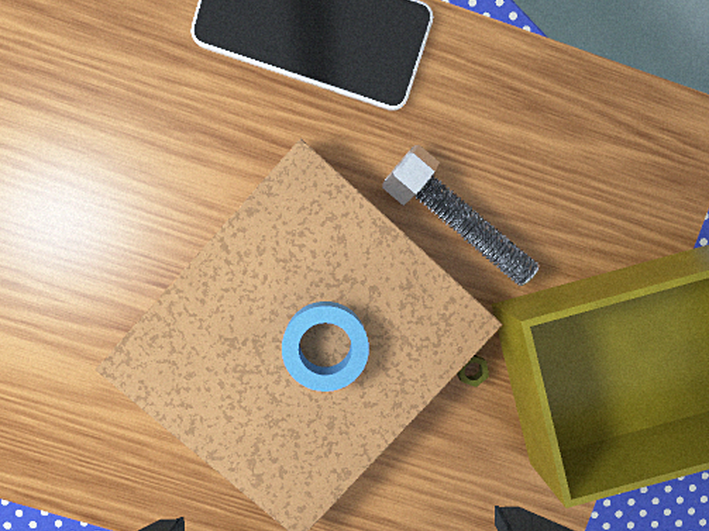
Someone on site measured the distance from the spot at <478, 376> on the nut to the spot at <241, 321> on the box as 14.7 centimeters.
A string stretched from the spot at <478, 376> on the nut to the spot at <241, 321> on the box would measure 14.7 centimeters.
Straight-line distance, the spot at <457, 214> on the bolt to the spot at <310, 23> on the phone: 13.6 centimeters.
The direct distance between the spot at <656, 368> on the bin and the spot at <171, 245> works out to 30.6 centimeters.
